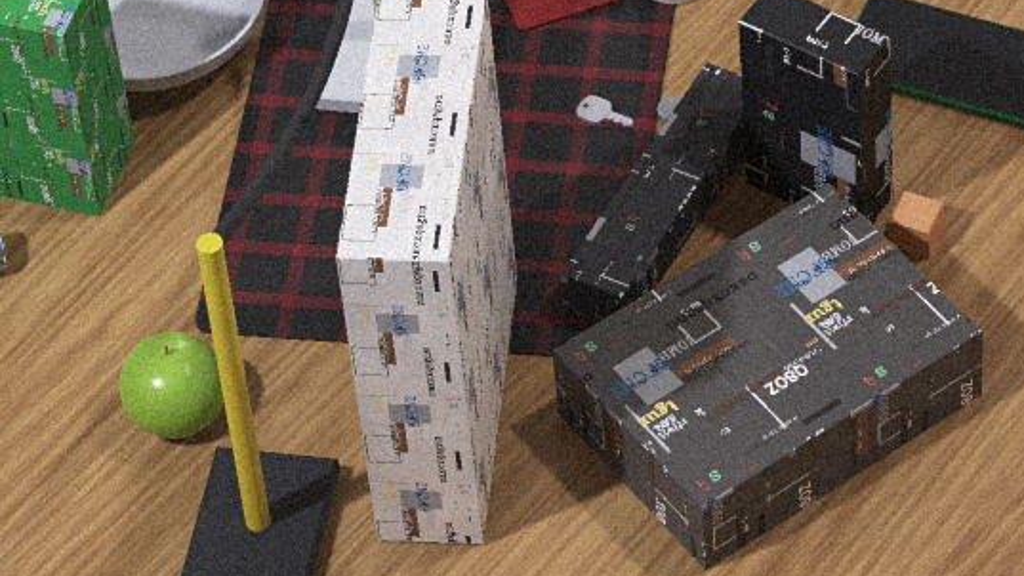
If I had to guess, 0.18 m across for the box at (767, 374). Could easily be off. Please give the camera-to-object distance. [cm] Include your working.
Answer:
True size ≈ 23.0 cm
Opposite edges: (613, 470), (922, 274)
Size in pixels = √((922 - 613)² + (470 - 274)²) = 366 px
Focal length ≈ 5040 px
Distance = focal length · true size / size in pixels = 5040 · 23.0 / 366 = 316.7 cm
